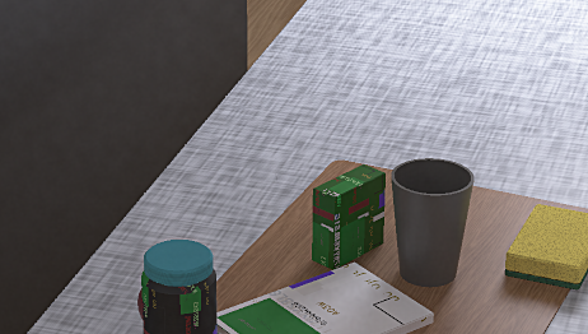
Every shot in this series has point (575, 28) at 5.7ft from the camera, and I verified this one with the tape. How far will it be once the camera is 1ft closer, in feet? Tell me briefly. That comes to 4.7ft.
